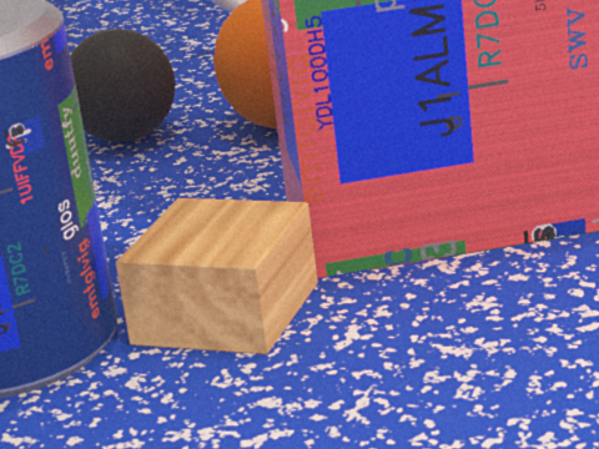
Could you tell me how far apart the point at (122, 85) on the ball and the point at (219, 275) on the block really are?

0.187 metres

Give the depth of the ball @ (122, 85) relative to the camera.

0.64 metres

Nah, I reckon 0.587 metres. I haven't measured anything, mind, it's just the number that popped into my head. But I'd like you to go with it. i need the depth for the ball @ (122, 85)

0.64 metres

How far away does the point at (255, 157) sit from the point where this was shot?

0.636 metres

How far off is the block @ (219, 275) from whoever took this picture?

0.475 metres

